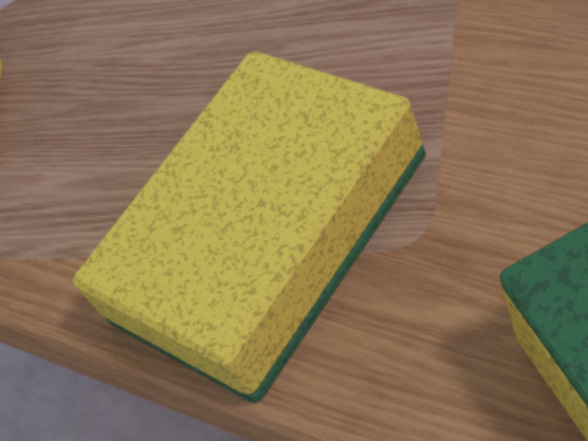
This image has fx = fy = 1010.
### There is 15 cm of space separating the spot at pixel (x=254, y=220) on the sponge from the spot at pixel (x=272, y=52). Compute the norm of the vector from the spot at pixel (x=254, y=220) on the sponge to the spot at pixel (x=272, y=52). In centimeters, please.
A straight line from the spot at pixel (x=254, y=220) on the sponge to the spot at pixel (x=272, y=52) would be 15 centimetres long.

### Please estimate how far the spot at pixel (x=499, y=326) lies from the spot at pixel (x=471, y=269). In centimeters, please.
The spot at pixel (x=499, y=326) and the spot at pixel (x=471, y=269) are 3.1 centimetres apart.

